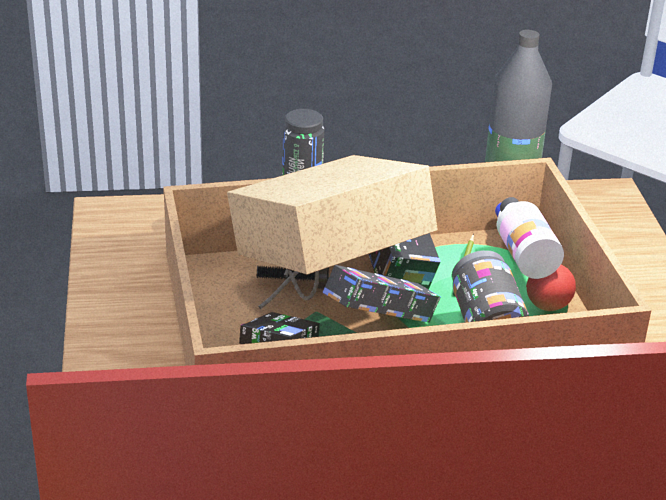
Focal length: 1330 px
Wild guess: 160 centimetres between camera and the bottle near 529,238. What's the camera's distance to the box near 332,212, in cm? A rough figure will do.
Around 174 centimetres.
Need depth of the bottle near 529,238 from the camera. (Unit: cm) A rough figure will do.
Somewhere near 183 centimetres.
